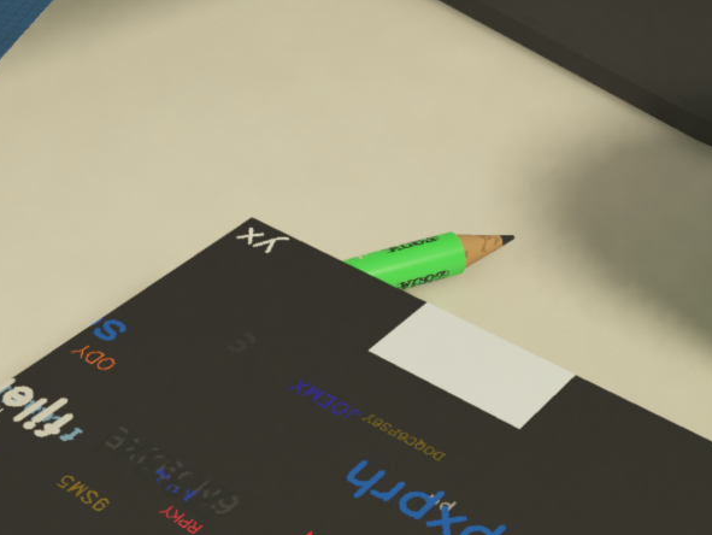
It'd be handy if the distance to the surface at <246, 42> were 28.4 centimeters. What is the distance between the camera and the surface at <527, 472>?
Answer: 24.8 centimeters
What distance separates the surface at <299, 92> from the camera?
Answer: 41 centimeters
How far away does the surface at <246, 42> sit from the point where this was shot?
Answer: 43.1 centimeters
